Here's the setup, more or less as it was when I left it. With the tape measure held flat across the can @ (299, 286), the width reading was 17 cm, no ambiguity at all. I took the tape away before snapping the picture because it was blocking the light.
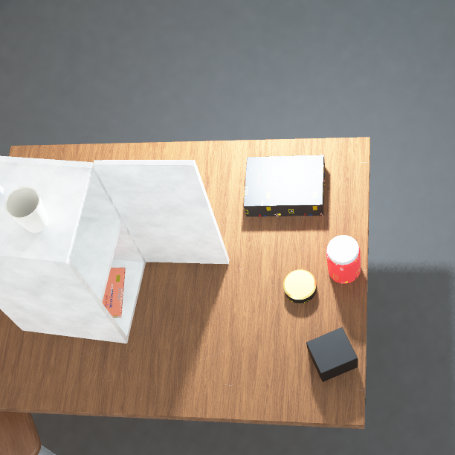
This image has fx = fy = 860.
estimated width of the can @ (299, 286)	17 cm.
